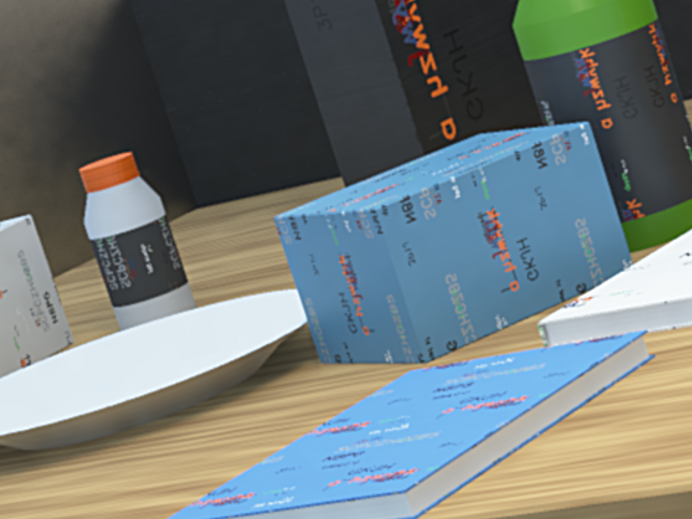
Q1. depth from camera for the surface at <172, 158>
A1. 216.2 centimeters

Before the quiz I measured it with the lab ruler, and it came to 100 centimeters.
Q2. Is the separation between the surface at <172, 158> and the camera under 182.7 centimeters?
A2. yes

